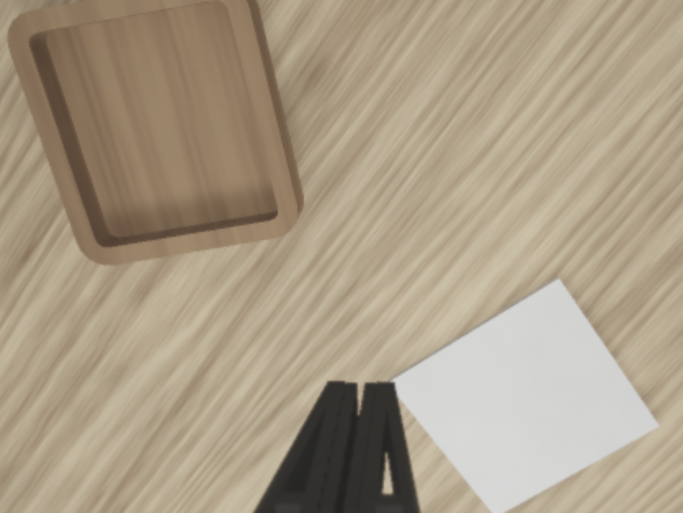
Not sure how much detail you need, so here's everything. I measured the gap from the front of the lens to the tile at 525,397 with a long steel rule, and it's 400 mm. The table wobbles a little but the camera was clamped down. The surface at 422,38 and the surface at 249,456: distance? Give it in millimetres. 275
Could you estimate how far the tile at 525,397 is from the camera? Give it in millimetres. 400
